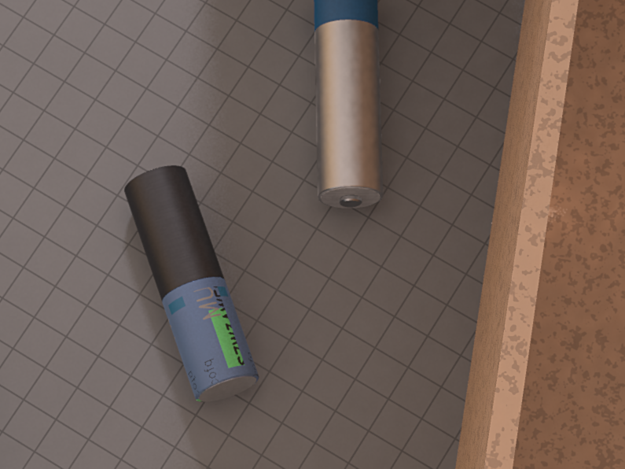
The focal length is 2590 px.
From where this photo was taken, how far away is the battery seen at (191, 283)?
about 548 millimeters
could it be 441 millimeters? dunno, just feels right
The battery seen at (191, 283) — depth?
about 548 millimeters
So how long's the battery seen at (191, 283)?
about 52 millimeters
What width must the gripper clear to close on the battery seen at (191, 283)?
about 14 millimeters
